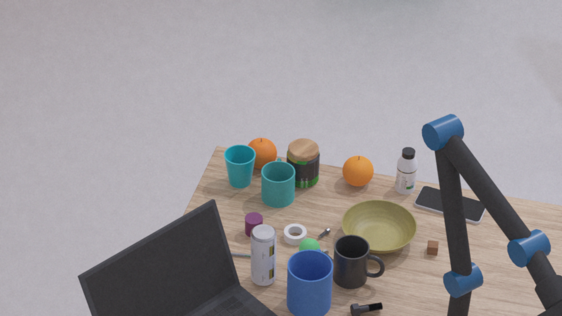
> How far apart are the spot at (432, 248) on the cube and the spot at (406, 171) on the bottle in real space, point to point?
roughly 0.21 m
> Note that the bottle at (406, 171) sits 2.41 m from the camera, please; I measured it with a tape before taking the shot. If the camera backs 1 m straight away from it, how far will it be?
It works out to 3.41 m.
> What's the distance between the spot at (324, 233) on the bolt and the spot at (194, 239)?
Straight line: 0.32 m.
